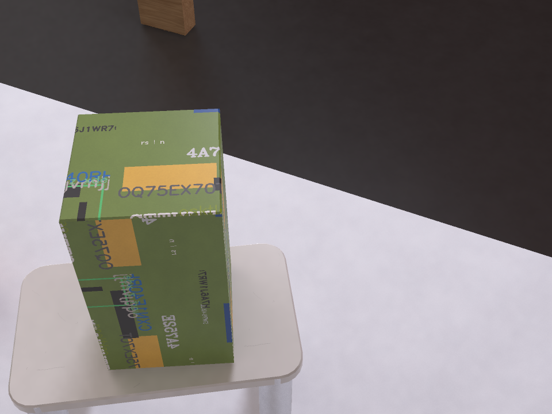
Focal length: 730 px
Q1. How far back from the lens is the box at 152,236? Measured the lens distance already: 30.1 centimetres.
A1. 30.1 centimetres

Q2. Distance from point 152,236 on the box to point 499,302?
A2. 33.9 centimetres

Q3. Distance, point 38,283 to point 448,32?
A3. 186.4 centimetres

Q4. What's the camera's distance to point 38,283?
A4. 41.5 centimetres

